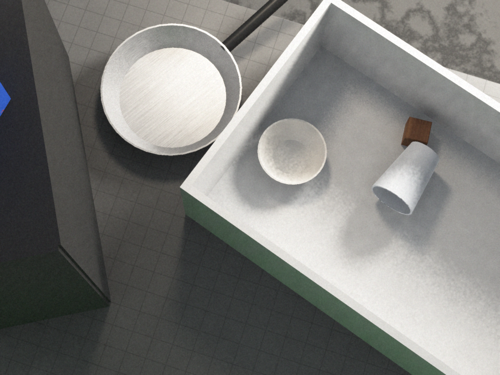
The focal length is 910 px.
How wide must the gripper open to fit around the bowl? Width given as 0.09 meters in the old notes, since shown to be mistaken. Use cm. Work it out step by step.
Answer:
Depth ~ 153.3 cm
Endpoints: (268, 127), (316, 175)
Size in the image = sqrt((316 - 268)**2 + (175 - 127)**2) = 68 px
Actual size = depth * size in the image / focal length = 153.3 * 68 / 910 = 11.5 cm
